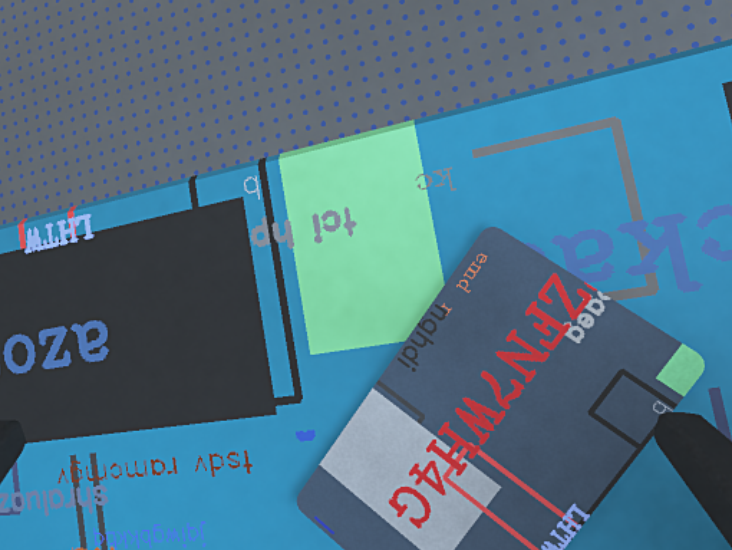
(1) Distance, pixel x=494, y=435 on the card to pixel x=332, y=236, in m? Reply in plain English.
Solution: Roughly 0.061 m.
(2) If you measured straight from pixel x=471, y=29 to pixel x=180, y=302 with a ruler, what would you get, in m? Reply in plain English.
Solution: I get 0.838 m.
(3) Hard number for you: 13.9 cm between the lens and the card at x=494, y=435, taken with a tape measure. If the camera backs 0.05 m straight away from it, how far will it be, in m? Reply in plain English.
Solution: That would be 0.189 m.
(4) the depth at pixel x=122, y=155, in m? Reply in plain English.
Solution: The camera is 1.059 m from pixel x=122, y=155.
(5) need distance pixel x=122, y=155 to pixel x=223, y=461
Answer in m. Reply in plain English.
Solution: I get 1.052 m.
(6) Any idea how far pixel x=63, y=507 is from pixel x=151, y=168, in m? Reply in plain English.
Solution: 0.98 m
